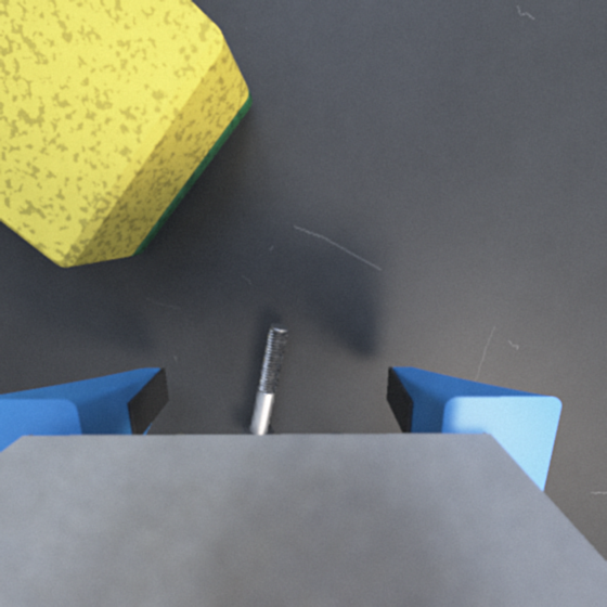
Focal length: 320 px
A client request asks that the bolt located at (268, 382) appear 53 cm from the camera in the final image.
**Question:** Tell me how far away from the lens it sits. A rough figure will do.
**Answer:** 13 cm

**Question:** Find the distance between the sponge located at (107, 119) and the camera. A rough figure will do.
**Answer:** 8 cm

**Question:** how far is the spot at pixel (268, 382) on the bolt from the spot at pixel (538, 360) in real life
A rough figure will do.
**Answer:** 11 cm

